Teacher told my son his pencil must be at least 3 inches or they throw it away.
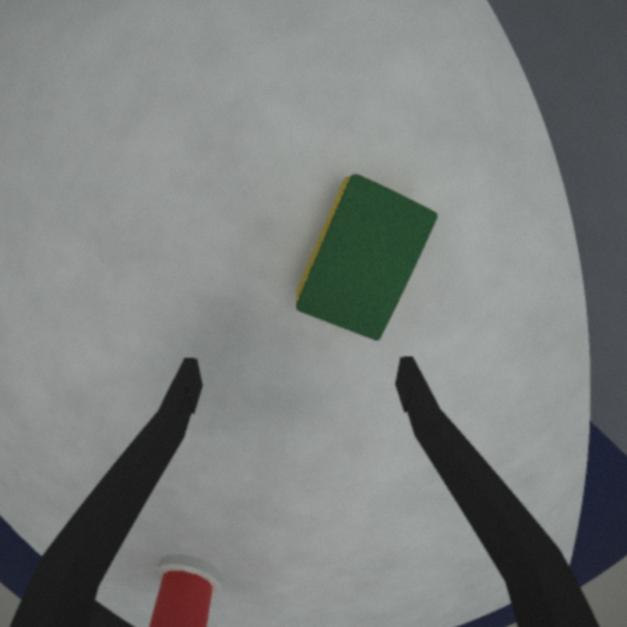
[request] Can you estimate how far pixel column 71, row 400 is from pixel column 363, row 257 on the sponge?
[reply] about 12 inches
